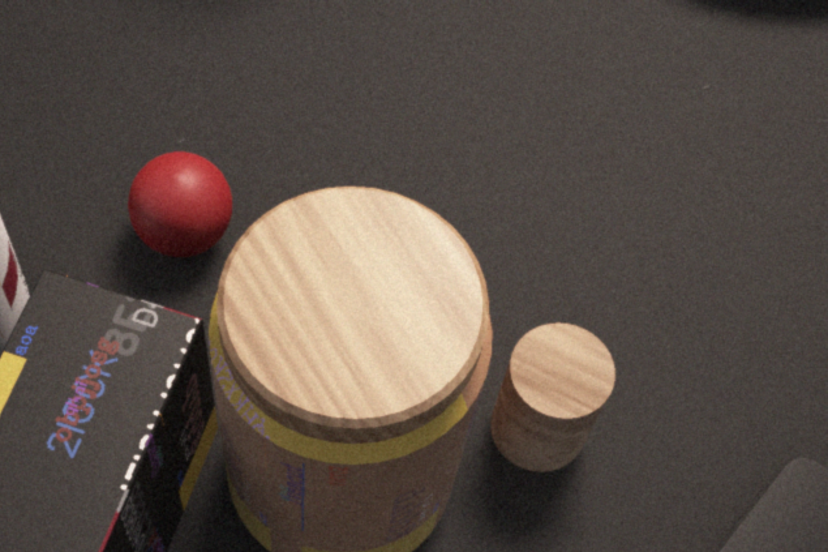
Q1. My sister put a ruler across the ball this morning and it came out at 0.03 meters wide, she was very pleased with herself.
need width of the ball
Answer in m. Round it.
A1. 0.03 meters.

